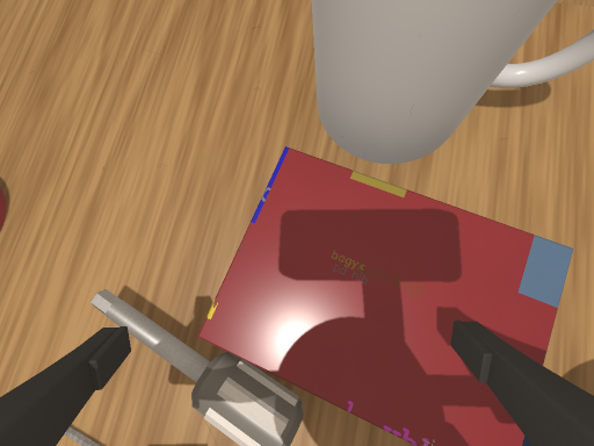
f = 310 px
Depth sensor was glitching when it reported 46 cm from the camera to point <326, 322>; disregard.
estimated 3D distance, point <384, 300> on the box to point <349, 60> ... 9 cm
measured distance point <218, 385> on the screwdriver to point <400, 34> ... 13 cm
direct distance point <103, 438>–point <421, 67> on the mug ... 20 cm
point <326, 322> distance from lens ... 12 cm
